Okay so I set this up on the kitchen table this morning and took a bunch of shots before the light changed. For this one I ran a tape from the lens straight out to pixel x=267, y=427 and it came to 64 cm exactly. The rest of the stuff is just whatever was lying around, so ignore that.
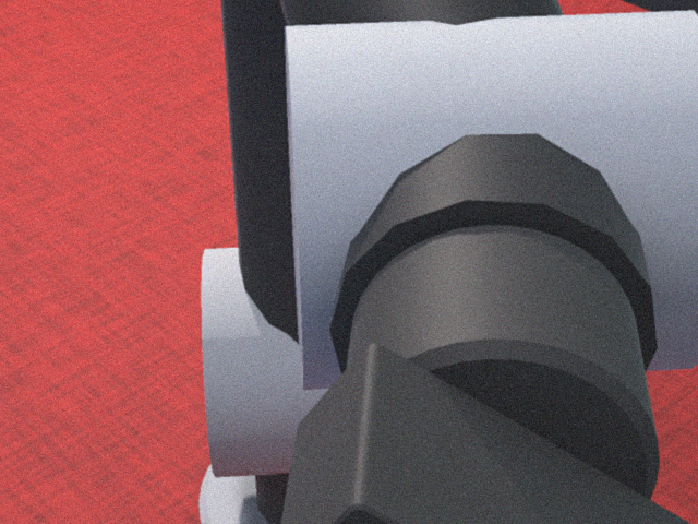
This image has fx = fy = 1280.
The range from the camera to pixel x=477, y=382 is 31 cm.
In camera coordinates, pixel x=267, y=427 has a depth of 64 cm.
